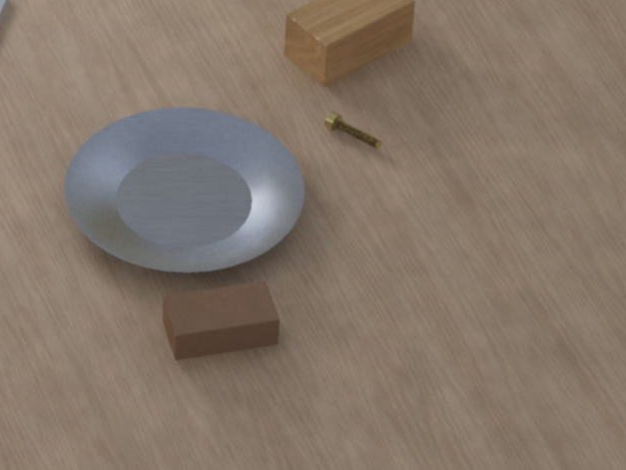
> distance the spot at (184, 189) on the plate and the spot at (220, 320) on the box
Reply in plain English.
The 3D distance between the spot at (184, 189) on the plate and the spot at (220, 320) on the box comes to 0.18 m.
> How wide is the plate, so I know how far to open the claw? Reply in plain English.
Measured across, the plate comes to 0.19 m.
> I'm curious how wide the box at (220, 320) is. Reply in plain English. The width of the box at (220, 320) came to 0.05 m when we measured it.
In reality, the box at (220, 320) is 0.05 m wide.
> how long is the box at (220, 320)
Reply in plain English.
Along its longest axis, the box at (220, 320) measures 0.09 m.
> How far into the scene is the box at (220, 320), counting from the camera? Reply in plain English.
The camera sees the box at (220, 320) at a depth of 2.43 m.
